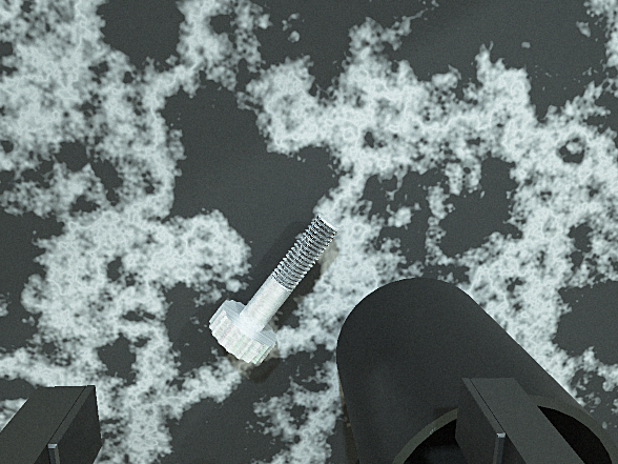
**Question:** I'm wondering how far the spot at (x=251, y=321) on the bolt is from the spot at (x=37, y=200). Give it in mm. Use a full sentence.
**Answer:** The Euclidean distance from the spot at (x=251, y=321) on the bolt to the spot at (x=37, y=200) measures 104 mm.

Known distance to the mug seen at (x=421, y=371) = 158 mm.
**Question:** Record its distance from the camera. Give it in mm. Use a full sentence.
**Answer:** The z-distance from the camera to the mug seen at (x=421, y=371) is 158 mm.

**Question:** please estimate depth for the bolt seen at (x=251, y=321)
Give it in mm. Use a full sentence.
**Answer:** Seen from the camera, the bolt seen at (x=251, y=321) lies at a depth of 206 mm.

